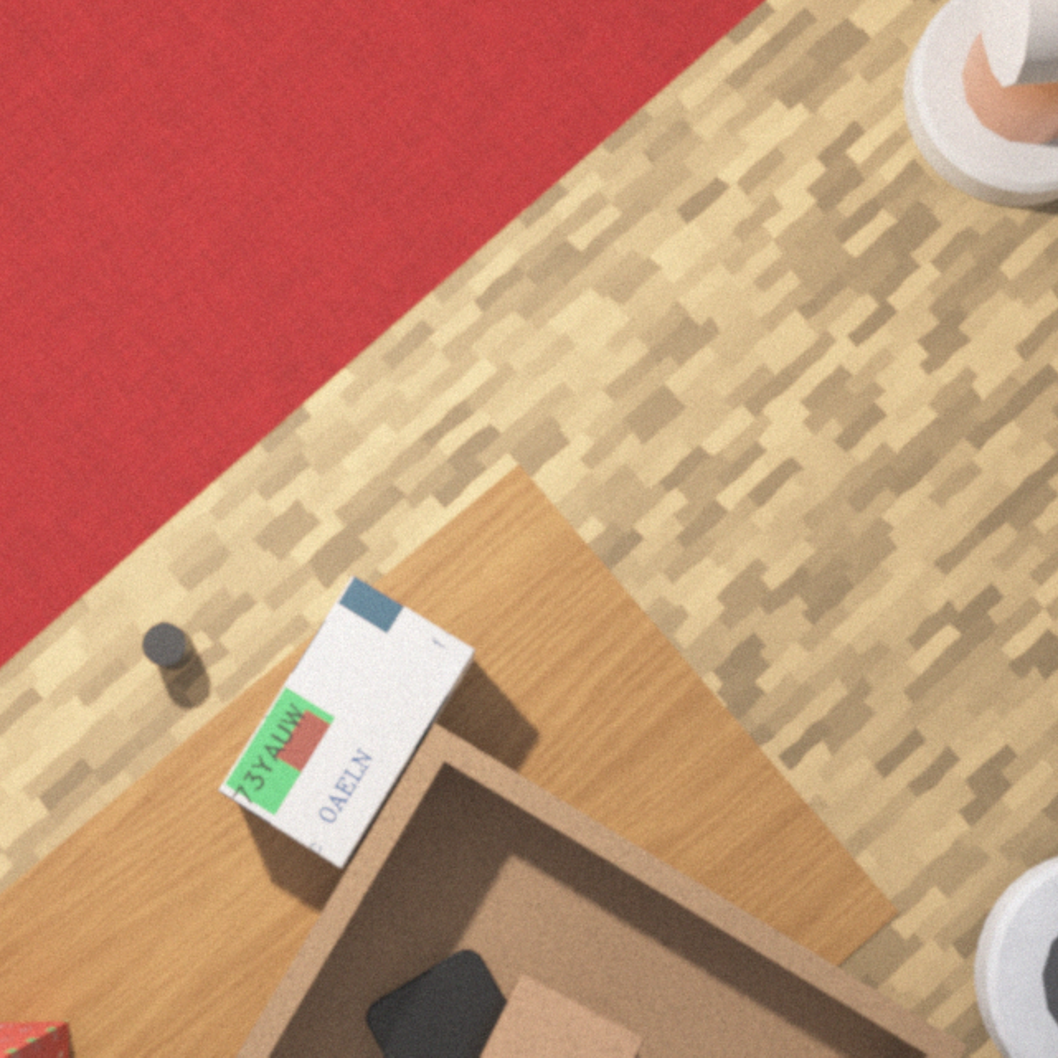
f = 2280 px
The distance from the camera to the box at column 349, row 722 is 1129 mm.
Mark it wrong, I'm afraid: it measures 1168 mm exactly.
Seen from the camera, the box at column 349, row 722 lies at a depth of 1168 mm.
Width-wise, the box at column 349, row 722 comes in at 75 mm.
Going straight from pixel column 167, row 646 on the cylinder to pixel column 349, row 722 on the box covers 113 mm.
